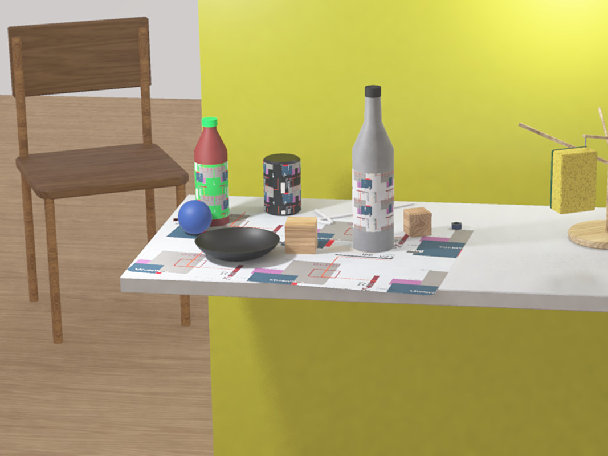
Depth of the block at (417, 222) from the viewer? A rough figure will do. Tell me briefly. About 309 centimeters.
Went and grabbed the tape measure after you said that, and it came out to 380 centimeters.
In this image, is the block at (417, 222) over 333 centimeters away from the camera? Yes.
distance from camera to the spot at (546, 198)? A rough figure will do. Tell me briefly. Depth: 428 centimeters.
